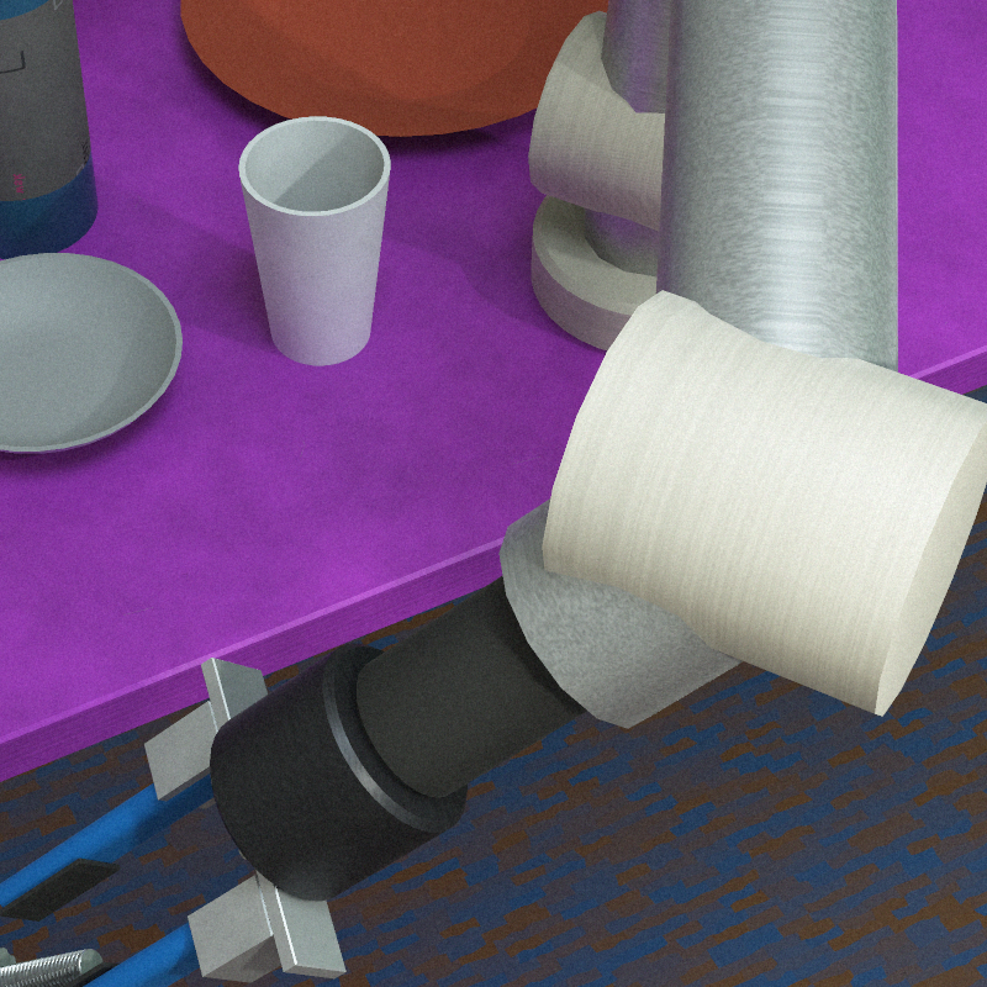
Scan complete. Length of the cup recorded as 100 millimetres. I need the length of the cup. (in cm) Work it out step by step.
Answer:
True size = 10.0 cm (given)
There's nothing to calculate: the length is 10.0 cm.
